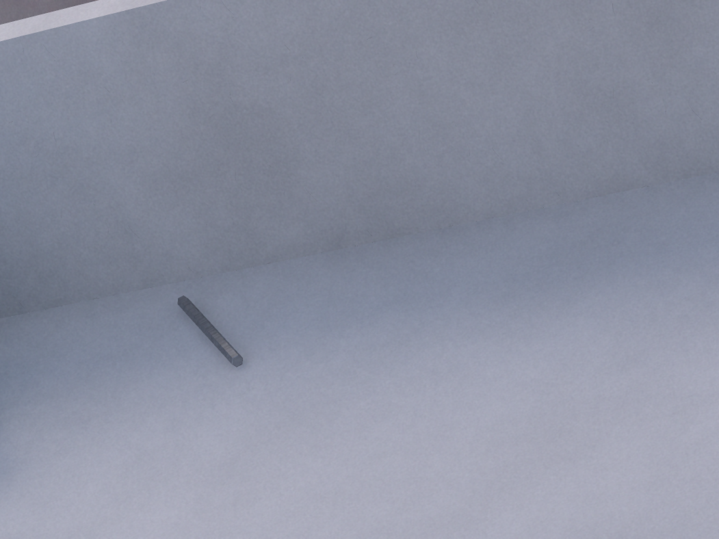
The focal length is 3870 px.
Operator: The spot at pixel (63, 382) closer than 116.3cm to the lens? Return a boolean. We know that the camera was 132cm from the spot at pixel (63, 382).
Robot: false
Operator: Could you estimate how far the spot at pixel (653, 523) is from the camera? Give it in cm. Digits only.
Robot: 106.2
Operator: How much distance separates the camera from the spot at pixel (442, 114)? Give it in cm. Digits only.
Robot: 128.5
